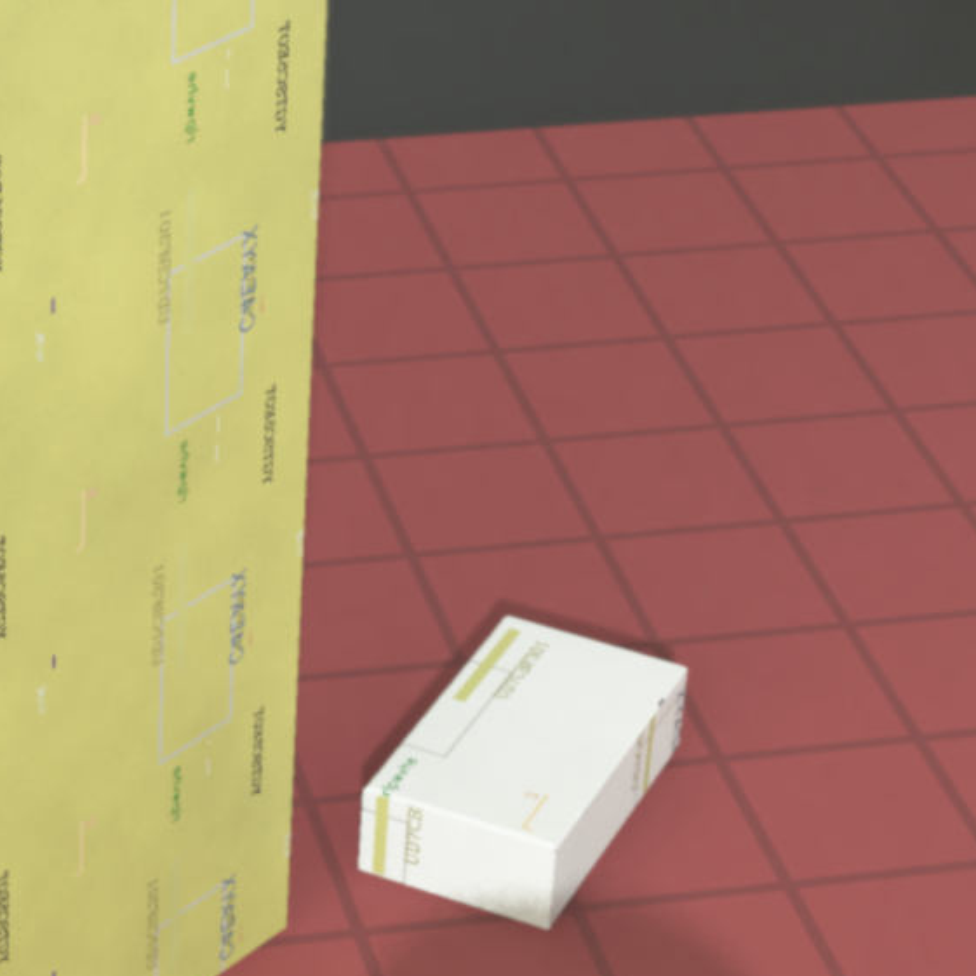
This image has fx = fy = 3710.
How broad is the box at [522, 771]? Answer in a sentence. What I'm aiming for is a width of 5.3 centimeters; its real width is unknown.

The box at [522, 771] has a width of 4.8 centimeters.

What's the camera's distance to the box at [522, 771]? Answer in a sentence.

The distance between the lens and the box at [522, 771] is 78.9 centimeters.

